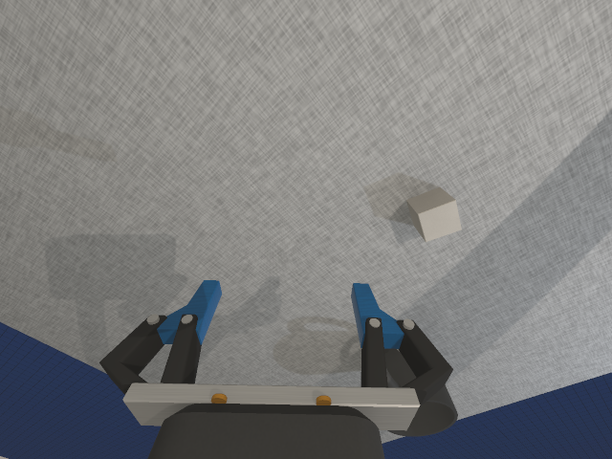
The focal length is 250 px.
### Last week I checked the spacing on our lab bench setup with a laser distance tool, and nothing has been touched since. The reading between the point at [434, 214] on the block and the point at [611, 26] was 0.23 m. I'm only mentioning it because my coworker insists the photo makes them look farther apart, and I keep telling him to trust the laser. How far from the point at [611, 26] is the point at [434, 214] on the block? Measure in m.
It's 0.23 m.

